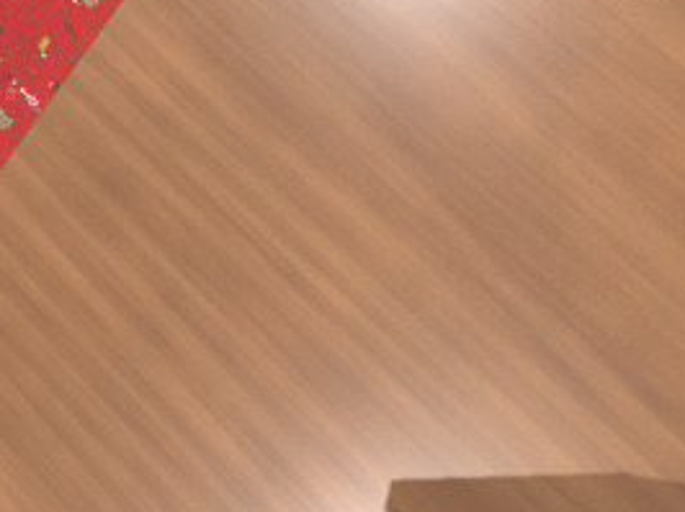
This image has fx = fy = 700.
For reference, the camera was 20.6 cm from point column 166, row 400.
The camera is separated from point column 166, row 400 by 20.6 cm.
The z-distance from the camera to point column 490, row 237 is 17.2 cm.
